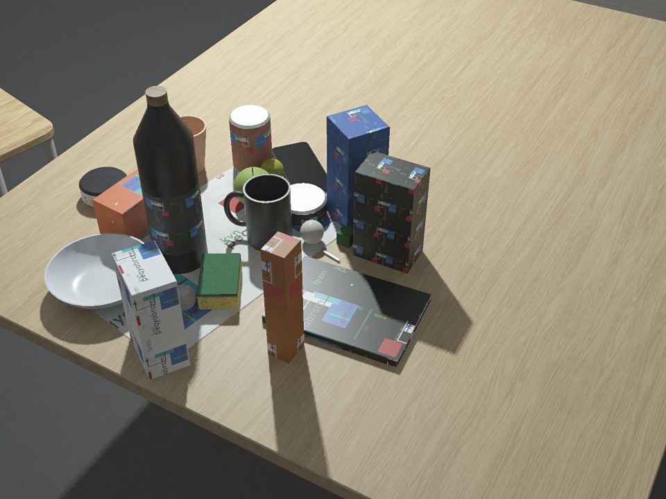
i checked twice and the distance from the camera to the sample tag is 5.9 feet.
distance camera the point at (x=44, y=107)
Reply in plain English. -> Measured from the camera, the point at (x=44, y=107) is 10.1 feet away.
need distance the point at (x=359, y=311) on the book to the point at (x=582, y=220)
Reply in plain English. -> The 3D distance between the point at (x=359, y=311) on the book and the point at (x=582, y=220) comes to 1.5 feet.
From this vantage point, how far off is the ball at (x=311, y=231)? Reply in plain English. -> The scene depth at the ball at (x=311, y=231) is 4.6 feet.
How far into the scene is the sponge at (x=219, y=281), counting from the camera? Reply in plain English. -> The sponge at (x=219, y=281) is at a depth of 4.3 feet.
